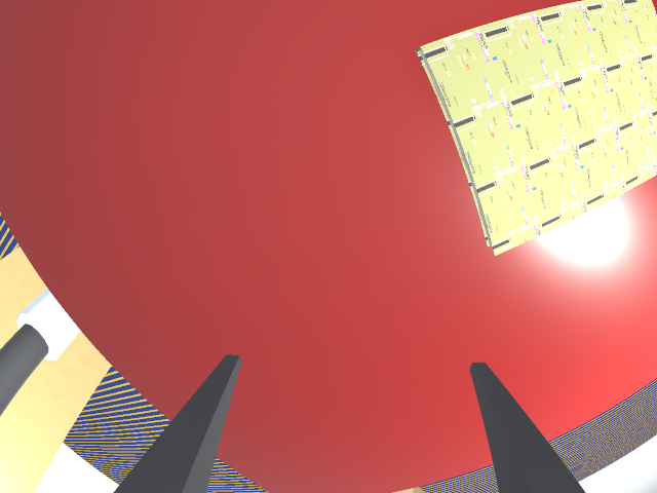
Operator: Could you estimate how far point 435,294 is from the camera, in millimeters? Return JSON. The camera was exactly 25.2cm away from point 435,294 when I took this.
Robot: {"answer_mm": 252}
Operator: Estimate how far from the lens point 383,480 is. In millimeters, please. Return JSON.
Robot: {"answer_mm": 410}
